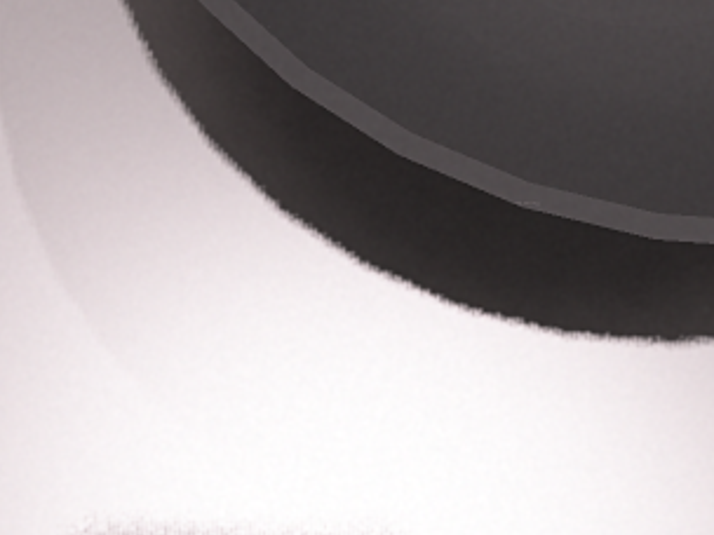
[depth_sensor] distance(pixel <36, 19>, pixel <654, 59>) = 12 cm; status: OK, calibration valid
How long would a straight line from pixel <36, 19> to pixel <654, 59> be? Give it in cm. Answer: 12 centimetres
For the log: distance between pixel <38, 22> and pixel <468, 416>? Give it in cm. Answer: 11.5 centimetres
